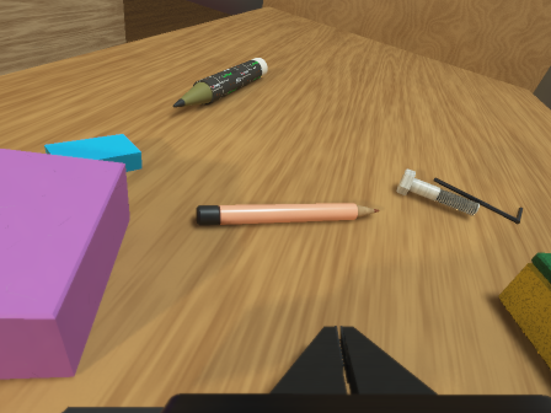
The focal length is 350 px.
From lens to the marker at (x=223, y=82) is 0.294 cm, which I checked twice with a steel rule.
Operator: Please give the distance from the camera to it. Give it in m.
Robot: Roughly 0.294 m. The 0.294 cm figure must have the wrong number or unit.
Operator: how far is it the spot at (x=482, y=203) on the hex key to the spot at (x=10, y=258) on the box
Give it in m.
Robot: 0.271 m.
